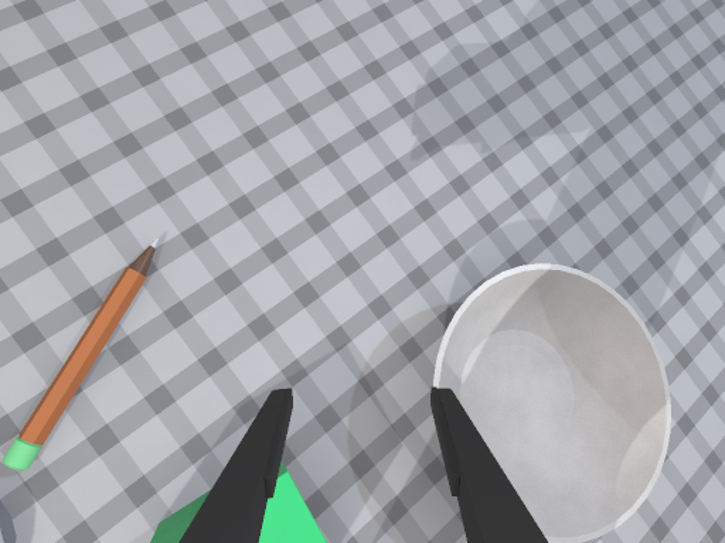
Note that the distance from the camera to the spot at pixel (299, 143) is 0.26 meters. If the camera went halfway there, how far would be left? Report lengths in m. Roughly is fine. 0.13 meters
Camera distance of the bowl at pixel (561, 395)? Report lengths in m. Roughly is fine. 0.27 meters
